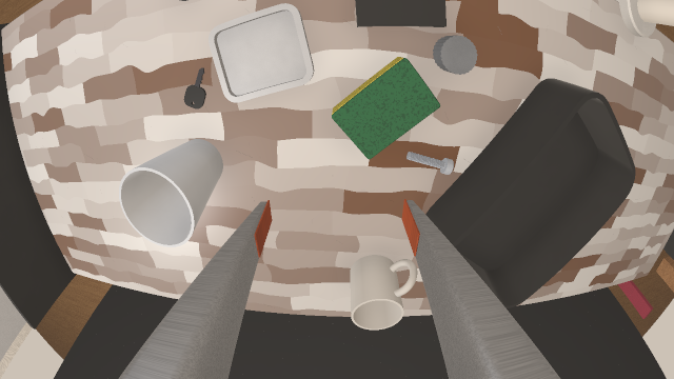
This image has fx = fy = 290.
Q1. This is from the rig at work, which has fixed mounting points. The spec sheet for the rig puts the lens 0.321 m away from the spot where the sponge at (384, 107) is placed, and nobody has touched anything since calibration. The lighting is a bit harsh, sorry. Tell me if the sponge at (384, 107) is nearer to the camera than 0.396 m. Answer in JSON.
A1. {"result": true}

